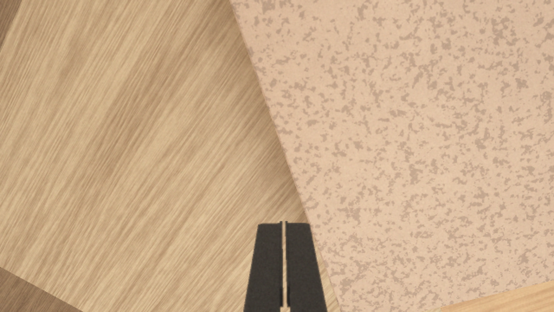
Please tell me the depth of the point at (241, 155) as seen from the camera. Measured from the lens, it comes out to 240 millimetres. 240 millimetres.
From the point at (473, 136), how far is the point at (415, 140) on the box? 22 millimetres.
